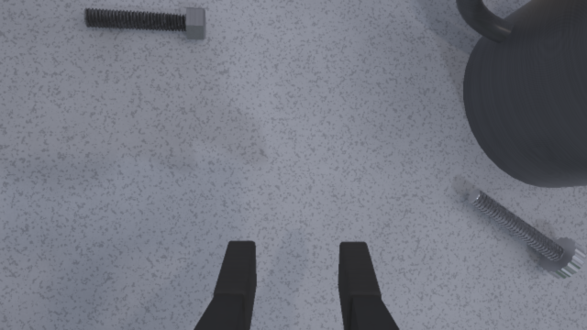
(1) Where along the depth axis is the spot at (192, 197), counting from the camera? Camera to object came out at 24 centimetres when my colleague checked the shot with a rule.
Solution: I'll go with the given 24 centimetres.
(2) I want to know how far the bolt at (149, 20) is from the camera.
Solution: The camera is 23.4 centimetres from the bolt at (149, 20).
